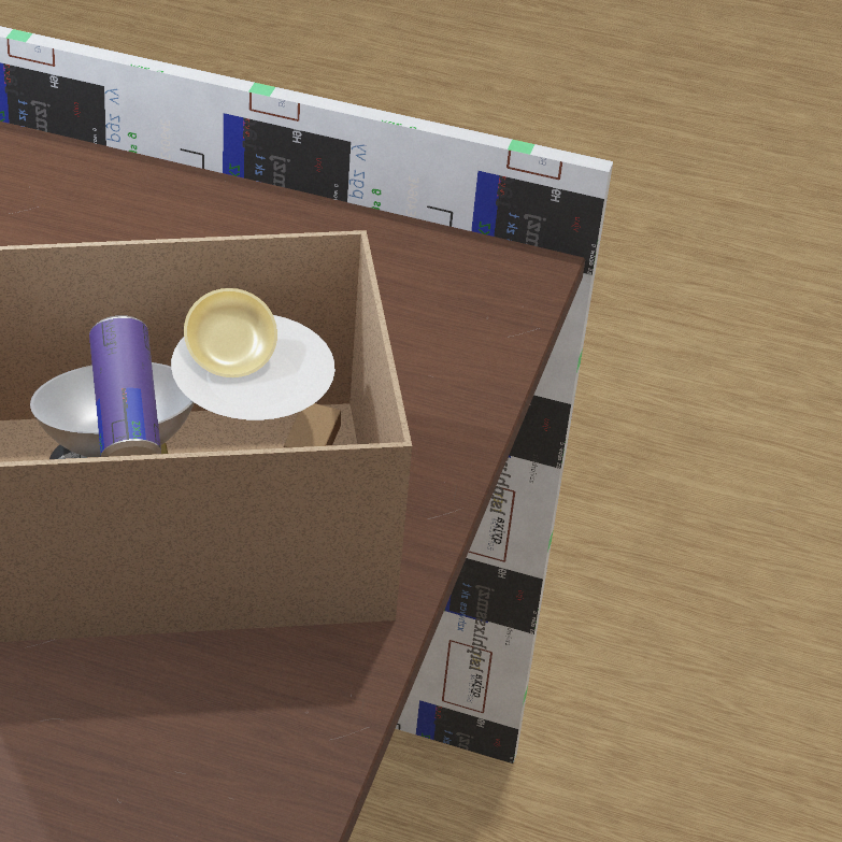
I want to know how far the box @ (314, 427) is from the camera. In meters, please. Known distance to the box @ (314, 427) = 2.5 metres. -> 2.5 metres, going by the figure you gave.
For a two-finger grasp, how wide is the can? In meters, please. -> 0.06 metres
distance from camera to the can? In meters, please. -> The camera is 2.29 metres from the can.
